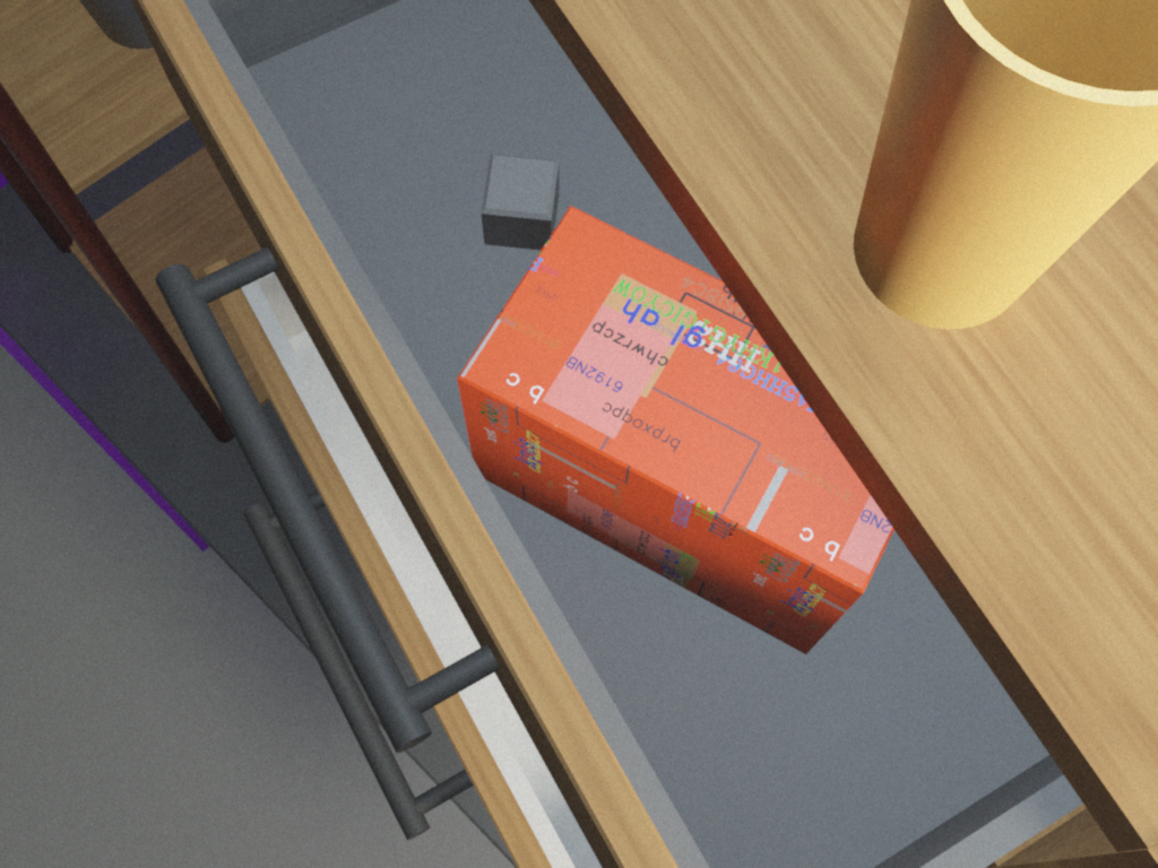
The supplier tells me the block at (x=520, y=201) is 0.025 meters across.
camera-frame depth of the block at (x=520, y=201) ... 0.425 meters
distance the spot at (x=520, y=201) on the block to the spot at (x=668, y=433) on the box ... 0.128 meters
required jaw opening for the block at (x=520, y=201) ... 0.025 meters
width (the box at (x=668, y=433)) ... 0.121 meters
